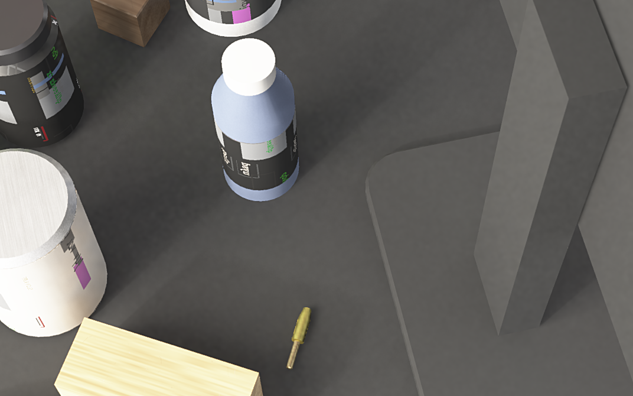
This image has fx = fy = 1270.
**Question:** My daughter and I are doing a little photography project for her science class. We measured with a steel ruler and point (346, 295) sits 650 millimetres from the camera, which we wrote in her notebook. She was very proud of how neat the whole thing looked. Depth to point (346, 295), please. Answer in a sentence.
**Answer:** No need to estimate: it's 650 millimetres.

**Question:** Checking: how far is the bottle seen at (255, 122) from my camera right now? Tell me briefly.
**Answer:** Depth: 608 millimetres.

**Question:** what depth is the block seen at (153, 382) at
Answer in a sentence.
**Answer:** The camera is 591 millimetres from the block seen at (153, 382).

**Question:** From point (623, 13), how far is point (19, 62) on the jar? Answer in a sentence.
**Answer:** It comes to 315 millimetres.

